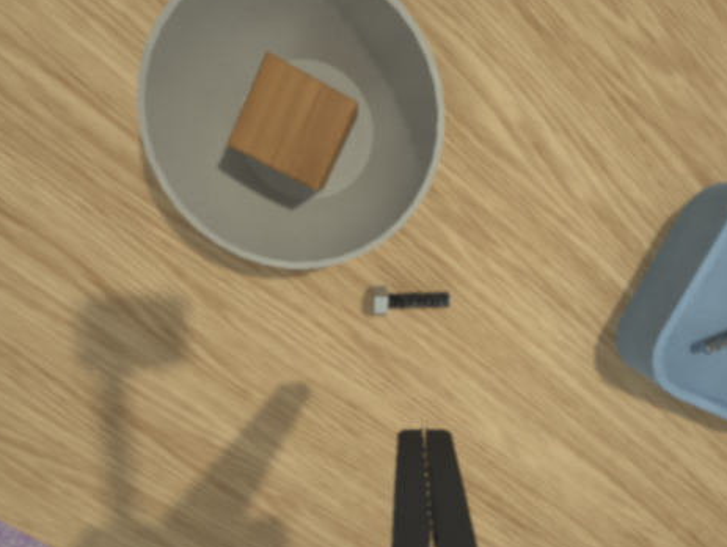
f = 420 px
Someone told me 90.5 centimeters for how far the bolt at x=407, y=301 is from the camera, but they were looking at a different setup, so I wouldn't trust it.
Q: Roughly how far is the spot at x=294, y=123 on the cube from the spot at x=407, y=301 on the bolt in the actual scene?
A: 10.9 centimeters
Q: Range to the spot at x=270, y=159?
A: 18.3 centimeters
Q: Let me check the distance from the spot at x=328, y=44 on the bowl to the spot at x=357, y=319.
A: 14.4 centimeters
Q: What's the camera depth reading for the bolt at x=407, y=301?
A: 23.2 centimeters
